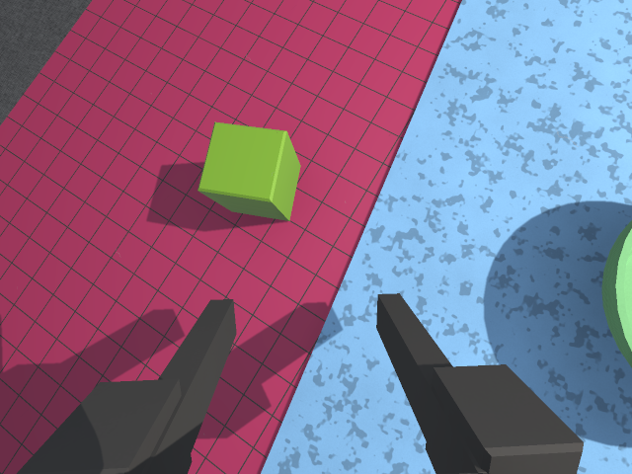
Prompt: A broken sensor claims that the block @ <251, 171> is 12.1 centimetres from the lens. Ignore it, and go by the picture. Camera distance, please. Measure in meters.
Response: approximately 0.14 metres

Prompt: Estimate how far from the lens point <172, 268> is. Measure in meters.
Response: approximately 0.184 metres

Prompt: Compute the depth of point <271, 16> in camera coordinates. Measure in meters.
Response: approximately 0.205 metres

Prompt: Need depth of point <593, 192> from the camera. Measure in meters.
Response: approximately 0.163 metres

